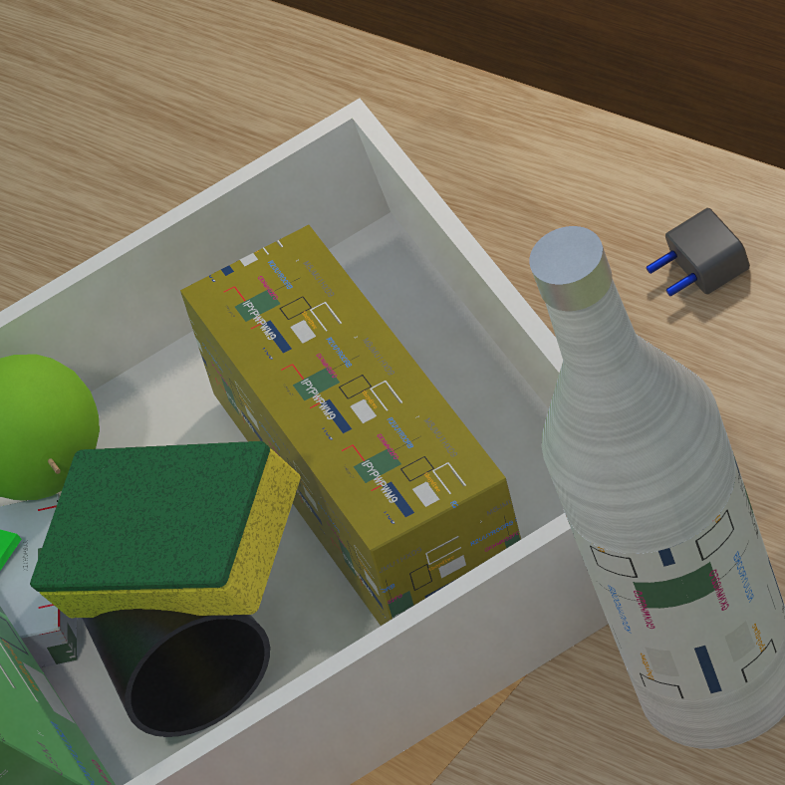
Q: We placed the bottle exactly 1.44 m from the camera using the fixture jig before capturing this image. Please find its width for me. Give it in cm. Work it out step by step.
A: Depth = 144.0 cm (from the question)
Edge pixels: (566, 514), (735, 457)
Span in the image = sqrt((735 - 566)**2 + (514 - 457)**2) = 178 px
Focal length ~ 4210 px
Real span = depth * span in the image / focal length = 144.0 * 178 / 4210 = 6.1 cm
